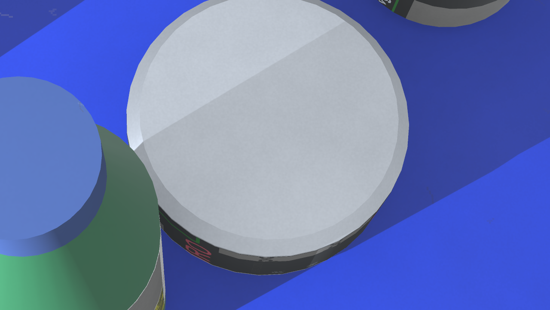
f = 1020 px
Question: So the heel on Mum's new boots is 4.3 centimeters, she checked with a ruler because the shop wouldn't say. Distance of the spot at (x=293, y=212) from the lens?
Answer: about 29.4 centimeters

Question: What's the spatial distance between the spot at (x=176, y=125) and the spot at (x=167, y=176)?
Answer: about 1.6 centimeters

